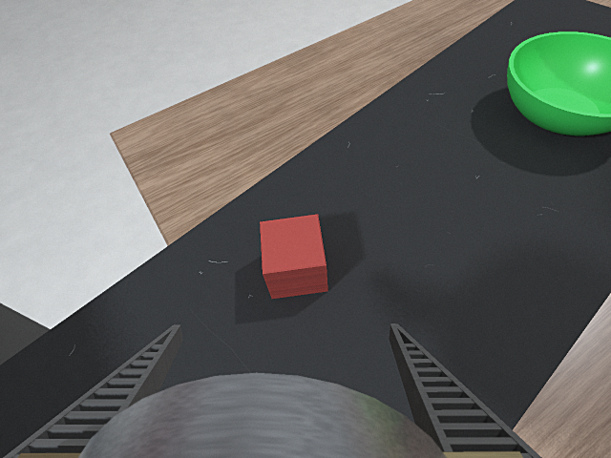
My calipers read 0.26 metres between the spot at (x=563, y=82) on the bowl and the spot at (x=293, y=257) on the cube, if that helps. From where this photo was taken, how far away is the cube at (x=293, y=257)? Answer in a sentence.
The distance from the camera to the cube at (x=293, y=257) is 0.19 metres.

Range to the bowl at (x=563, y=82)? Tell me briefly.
The scene depth at the bowl at (x=563, y=82) is 0.29 metres.

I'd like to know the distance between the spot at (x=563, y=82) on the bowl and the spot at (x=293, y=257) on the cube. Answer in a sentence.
In the real scene, the spot at (x=563, y=82) on the bowl and the spot at (x=293, y=257) on the cube are separated by 0.26 metres, point to point.

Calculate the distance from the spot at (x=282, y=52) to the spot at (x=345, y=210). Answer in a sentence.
Between the spot at (x=282, y=52) and the spot at (x=345, y=210), the distance is 1.49 metres.

